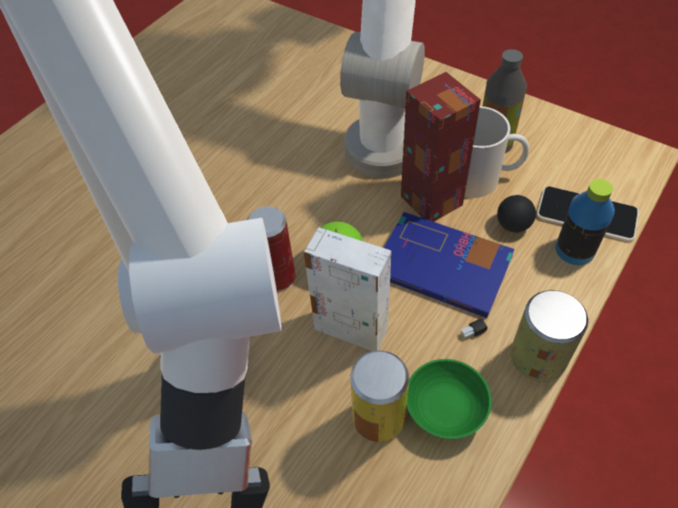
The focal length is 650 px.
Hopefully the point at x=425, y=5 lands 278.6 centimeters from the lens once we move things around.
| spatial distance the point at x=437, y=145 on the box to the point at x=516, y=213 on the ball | 17.2 centimeters |
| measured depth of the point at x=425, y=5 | 290.8 centimeters |
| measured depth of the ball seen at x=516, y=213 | 94.7 centimeters |
